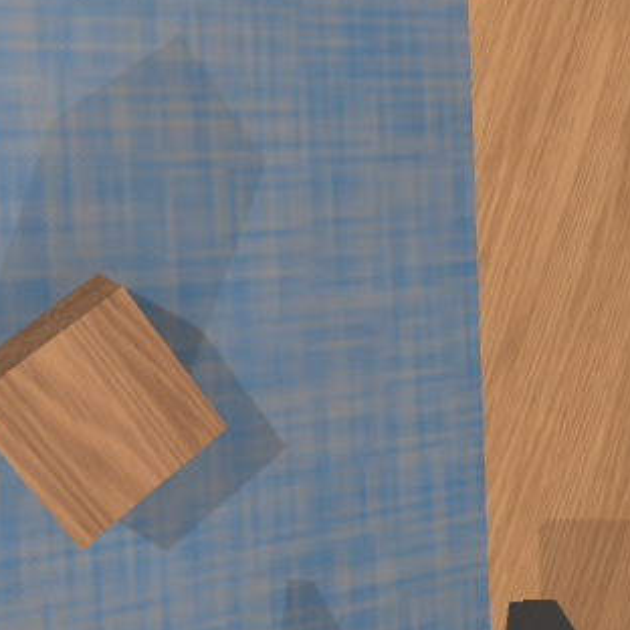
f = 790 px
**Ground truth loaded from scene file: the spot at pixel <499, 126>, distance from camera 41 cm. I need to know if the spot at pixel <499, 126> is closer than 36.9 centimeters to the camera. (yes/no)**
no

